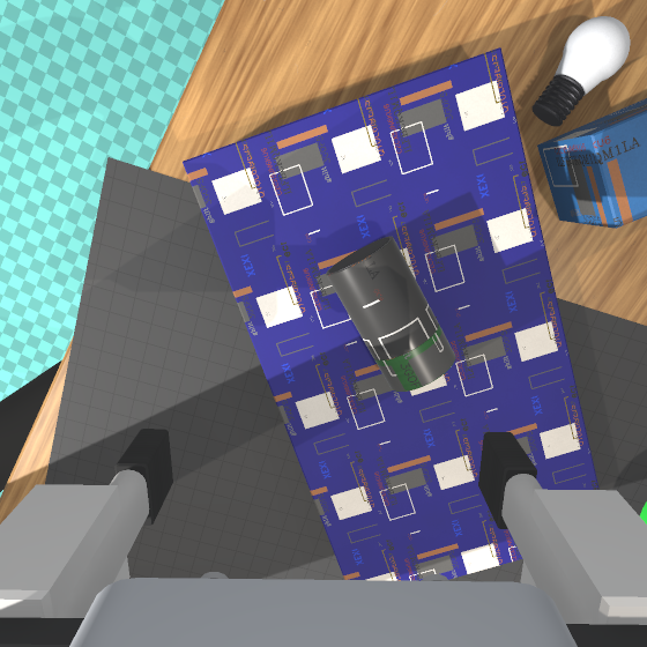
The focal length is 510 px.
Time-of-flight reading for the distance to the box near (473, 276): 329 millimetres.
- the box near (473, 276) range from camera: 329 millimetres
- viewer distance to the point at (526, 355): 343 millimetres
